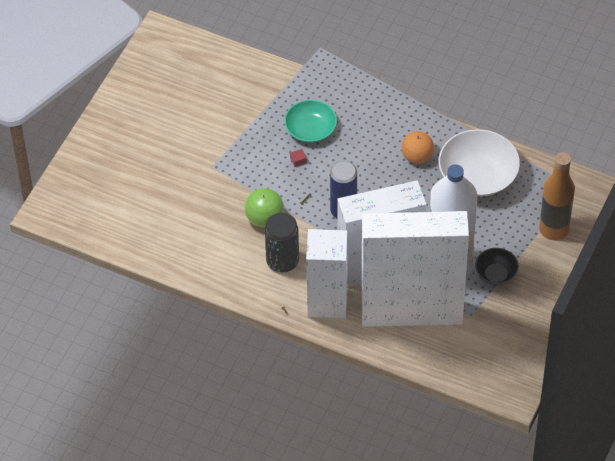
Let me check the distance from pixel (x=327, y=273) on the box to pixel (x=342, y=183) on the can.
0.8 feet
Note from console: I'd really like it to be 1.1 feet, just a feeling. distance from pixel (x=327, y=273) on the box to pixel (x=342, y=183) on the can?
0.8 feet
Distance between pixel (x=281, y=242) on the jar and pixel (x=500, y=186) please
1.6 feet
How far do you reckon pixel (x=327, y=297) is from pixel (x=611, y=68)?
6.1 feet
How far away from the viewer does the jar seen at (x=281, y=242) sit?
15.4 feet
